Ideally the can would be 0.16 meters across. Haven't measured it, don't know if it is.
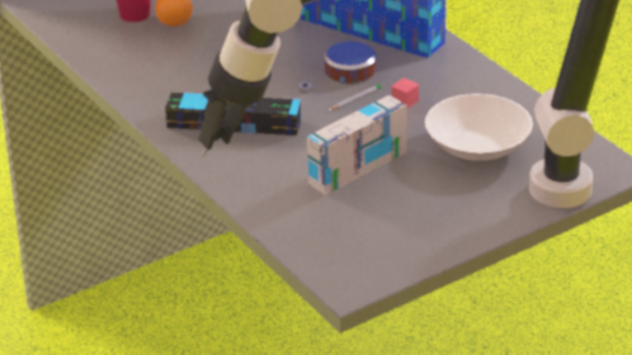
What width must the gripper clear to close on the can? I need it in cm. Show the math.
Depth ≈ 301.1 cm
Edge pixels: (324, 62), (375, 62)
Span in pixels = 375 - 324 = 51 px
Focal length ≈ 1860 px
Physical span = depth · span in pixels / focal length = 301.1 · 51 / 1860 = 8.3 cm
